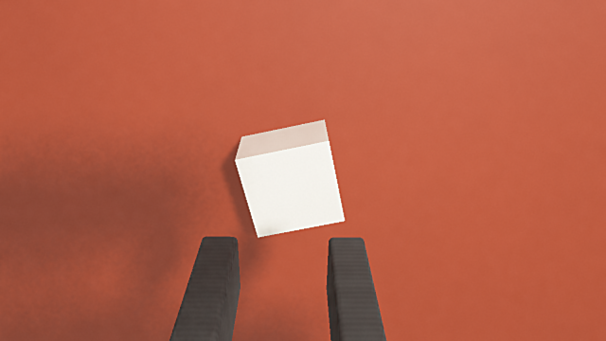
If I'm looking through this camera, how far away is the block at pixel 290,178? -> 161 mm
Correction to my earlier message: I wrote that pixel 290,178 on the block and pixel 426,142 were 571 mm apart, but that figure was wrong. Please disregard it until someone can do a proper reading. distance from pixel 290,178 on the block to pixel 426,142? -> 59 mm
